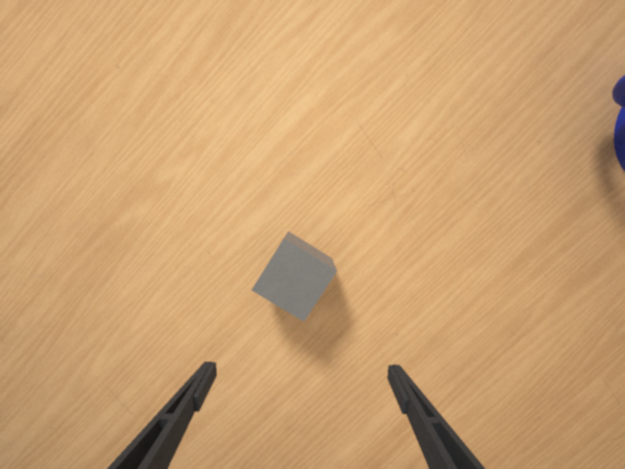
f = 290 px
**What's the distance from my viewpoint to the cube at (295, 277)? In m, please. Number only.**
0.157

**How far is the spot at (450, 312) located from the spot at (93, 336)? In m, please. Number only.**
0.243

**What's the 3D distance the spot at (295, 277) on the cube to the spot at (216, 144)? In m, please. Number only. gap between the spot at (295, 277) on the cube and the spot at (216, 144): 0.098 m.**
0.098

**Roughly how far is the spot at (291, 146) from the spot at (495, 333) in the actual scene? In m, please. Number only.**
0.188

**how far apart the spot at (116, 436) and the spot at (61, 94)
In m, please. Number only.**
0.232

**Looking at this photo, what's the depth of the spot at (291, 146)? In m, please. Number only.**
0.182

